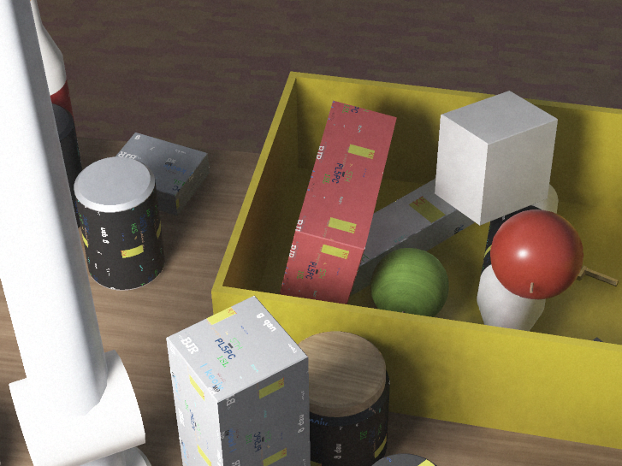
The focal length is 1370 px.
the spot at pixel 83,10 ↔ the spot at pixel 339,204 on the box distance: 202.4 centimeters.
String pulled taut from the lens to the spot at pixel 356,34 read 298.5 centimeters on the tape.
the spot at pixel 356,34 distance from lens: 298.5 centimeters.
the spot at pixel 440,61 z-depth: 291.3 centimeters.
